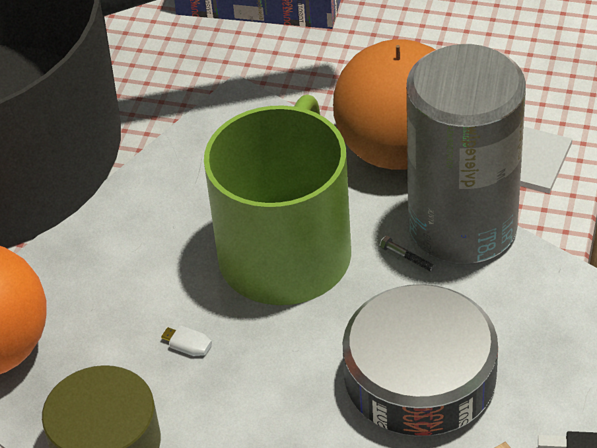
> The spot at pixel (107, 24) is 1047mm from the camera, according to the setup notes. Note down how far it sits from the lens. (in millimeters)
1047mm
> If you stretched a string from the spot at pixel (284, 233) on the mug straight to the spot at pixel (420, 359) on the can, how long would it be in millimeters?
Approx. 97mm
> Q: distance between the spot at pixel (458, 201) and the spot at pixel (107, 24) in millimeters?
Approx. 309mm
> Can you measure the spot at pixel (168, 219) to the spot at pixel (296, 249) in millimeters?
Approx. 110mm
